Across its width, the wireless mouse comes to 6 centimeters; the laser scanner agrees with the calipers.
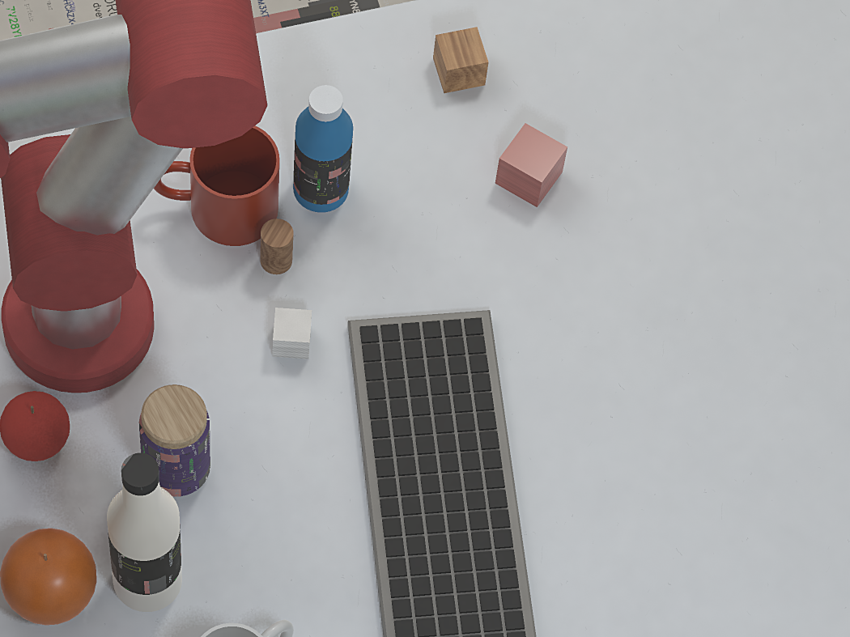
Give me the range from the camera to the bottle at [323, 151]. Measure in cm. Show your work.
Real span: about 5.1 cm
Opposite edges: (295, 147), (352, 150)
Span in pixels = sqrt((352 - 295)^2 + (150 - 147)^2) = 57 px
Focal length: about 2810 px
Distance from the camera = focal length * real span / span in pixels = 2810 * 5.1 / 57 = 251.4 cm
